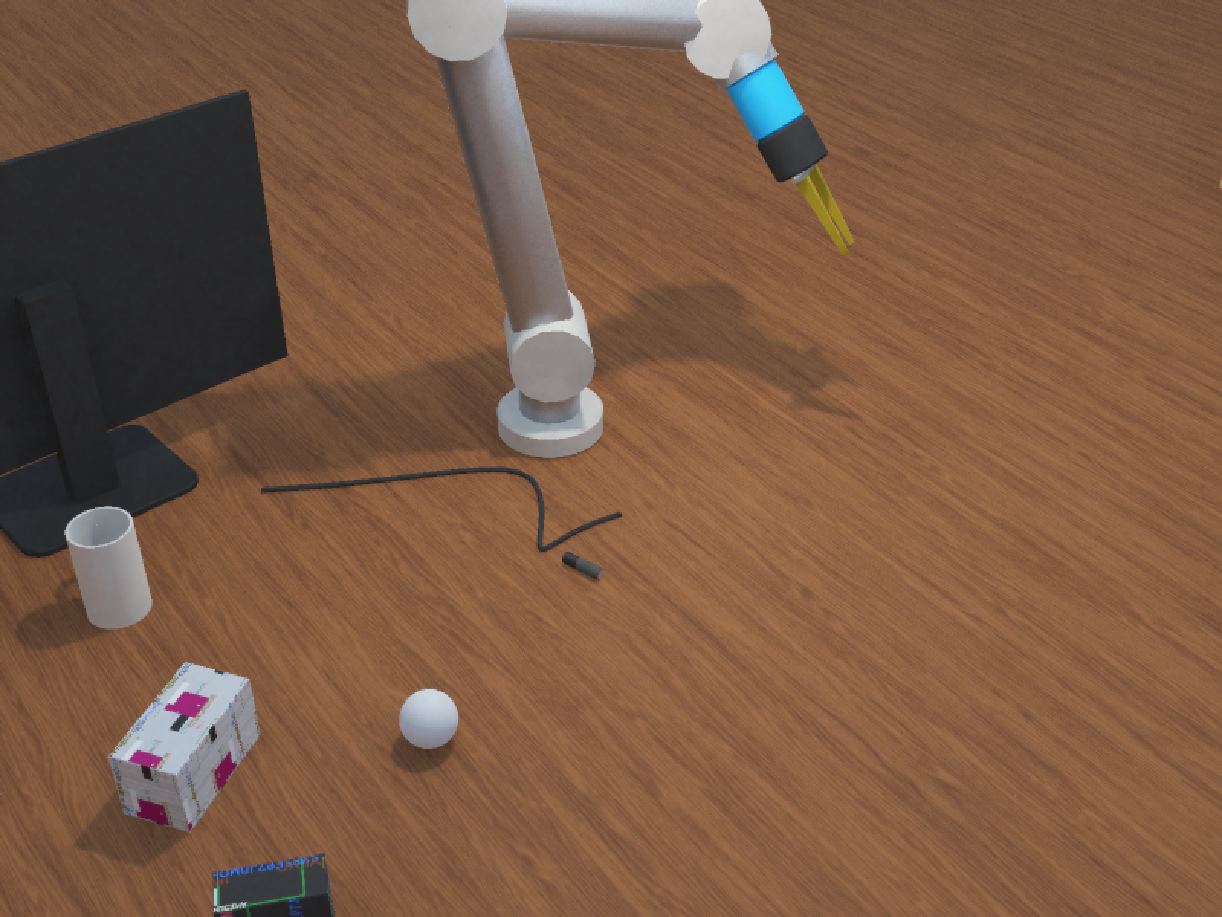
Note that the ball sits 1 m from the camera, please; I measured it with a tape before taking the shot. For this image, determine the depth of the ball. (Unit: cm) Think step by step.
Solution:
Distance from the camera = 100.0 cm, as given
There's nothing to calculate: the depth is 100.0 cm.
